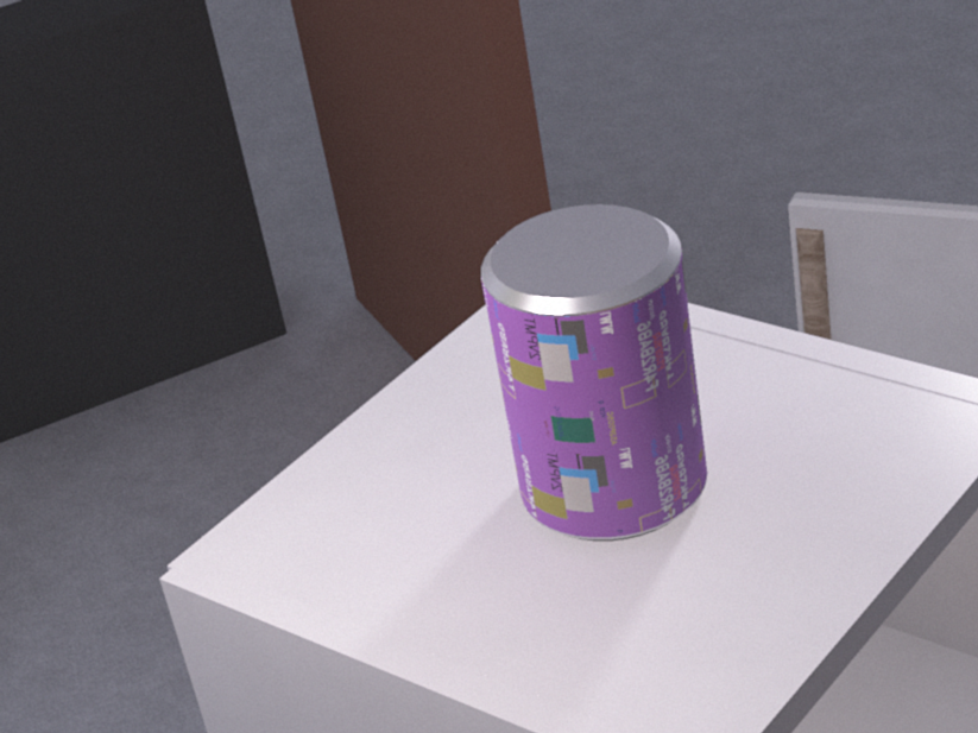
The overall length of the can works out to 5 inches.
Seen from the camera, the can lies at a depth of 30 inches.
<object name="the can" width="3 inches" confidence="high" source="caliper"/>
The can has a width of 3 inches.
